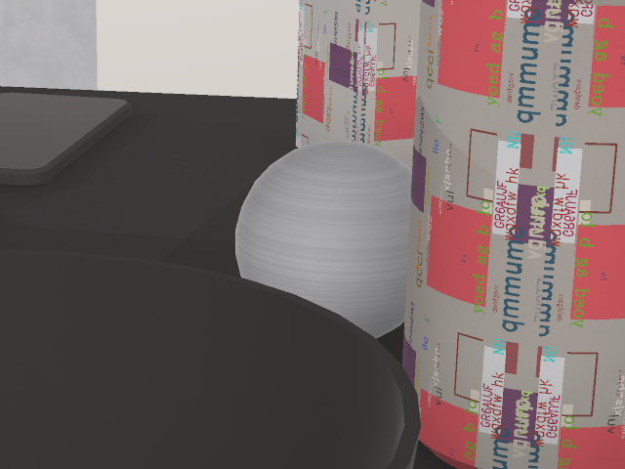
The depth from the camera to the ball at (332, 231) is 0.449 metres.
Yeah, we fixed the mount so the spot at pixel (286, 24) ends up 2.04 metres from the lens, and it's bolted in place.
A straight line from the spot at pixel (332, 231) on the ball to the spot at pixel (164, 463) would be 0.126 metres long.
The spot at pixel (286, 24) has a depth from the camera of 2.04 metres.
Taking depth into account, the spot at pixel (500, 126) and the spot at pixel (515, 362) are 0.063 metres apart.
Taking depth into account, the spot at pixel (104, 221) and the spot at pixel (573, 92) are 0.311 metres apart.
